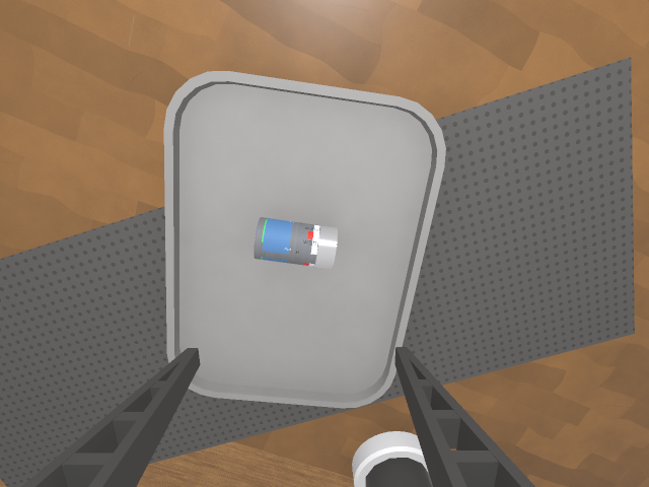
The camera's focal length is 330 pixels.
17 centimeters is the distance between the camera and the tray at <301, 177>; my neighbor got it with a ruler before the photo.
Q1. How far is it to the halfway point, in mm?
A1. 85mm.

